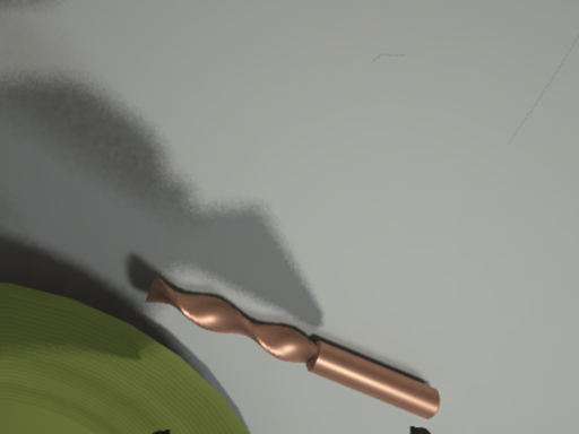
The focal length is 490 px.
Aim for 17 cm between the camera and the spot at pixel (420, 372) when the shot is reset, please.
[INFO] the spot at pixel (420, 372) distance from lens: 20 cm.
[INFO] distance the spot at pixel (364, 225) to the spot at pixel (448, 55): 7 cm.
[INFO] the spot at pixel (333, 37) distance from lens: 18 cm.
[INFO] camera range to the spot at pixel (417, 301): 20 cm.
